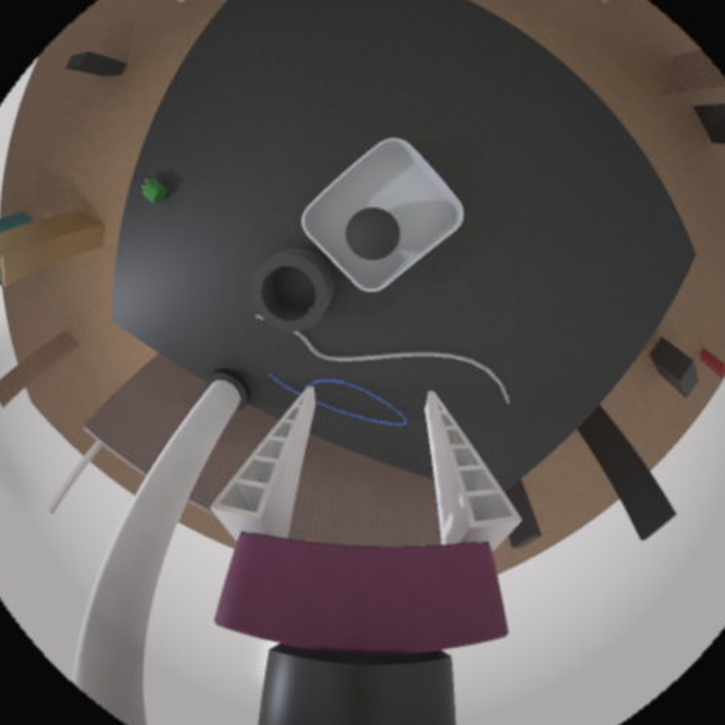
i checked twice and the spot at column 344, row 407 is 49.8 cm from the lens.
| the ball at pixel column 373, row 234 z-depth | 28.2 cm |
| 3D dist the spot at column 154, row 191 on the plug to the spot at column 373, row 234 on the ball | 36.1 cm |
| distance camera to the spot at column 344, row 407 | 49.8 cm |
